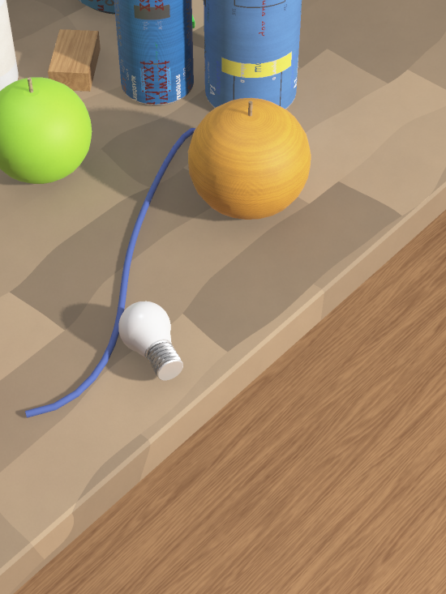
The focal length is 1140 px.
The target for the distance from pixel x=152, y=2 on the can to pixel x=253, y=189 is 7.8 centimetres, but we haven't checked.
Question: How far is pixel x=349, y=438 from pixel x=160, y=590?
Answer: 31.6 centimetres

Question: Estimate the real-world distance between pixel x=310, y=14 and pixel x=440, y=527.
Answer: 72.3 centimetres

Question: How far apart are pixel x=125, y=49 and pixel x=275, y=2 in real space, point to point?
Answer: 11.7 centimetres

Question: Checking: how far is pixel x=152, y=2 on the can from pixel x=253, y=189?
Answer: 15.3 centimetres

